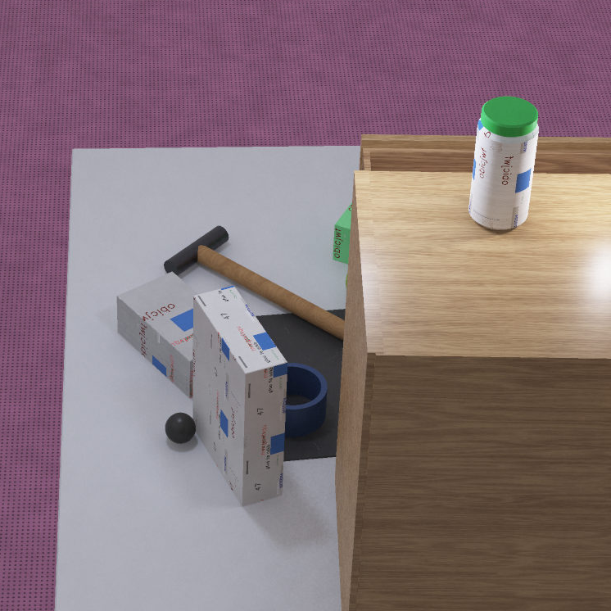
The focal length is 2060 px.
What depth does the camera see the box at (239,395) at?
2.47 m
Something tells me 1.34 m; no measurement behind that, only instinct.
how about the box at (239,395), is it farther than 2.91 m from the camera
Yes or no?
no
